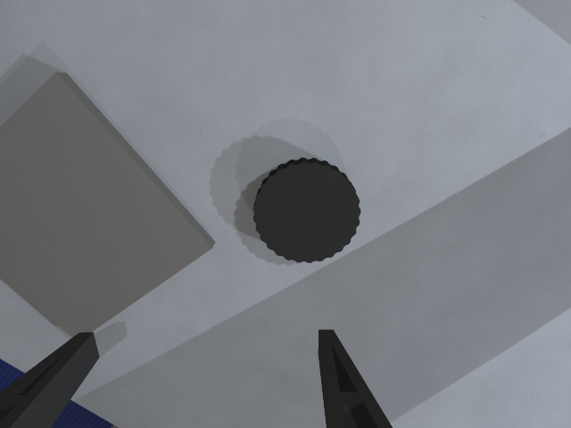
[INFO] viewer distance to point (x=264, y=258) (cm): 19.3
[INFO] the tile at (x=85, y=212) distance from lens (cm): 17.8
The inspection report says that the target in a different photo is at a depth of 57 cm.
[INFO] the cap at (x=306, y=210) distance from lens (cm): 17
